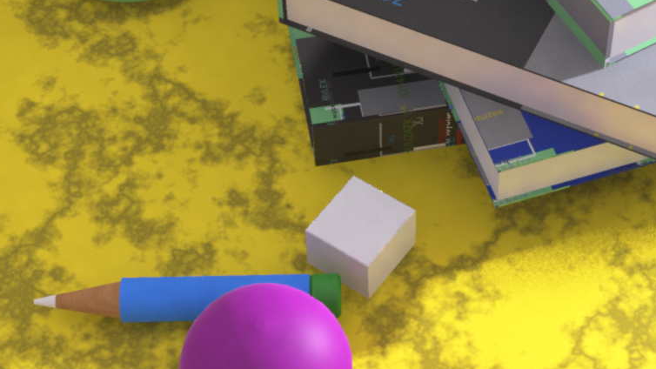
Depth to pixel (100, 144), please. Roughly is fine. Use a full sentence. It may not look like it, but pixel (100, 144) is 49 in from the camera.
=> In camera coordinates, pixel (100, 144) has a depth of 49 in.
